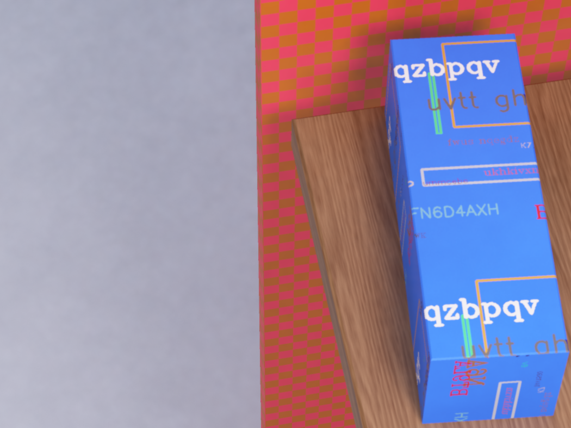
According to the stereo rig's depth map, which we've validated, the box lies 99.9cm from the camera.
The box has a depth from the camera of 99.9cm.
